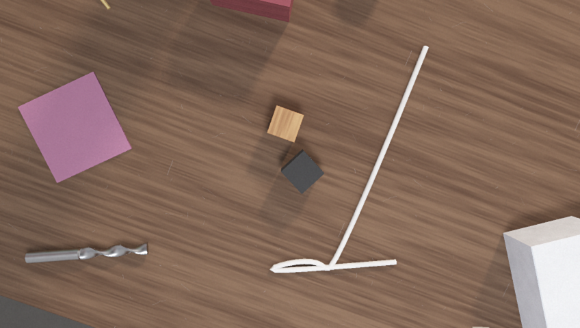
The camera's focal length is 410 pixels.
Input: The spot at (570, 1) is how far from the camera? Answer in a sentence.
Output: The spot at (570, 1) is at a depth of 40.5 cm.
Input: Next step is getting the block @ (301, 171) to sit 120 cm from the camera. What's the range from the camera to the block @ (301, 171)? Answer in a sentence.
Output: The scene depth at the block @ (301, 171) is 38.8 cm.
